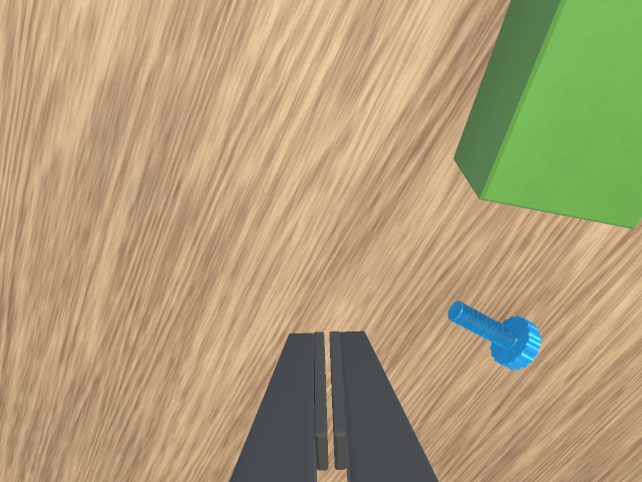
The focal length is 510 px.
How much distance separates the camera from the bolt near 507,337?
About 184 mm
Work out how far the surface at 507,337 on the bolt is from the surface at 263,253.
About 92 mm
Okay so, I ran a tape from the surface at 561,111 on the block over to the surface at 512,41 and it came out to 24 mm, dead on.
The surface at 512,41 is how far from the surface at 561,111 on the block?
24 mm
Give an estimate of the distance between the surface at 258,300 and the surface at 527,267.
About 98 mm
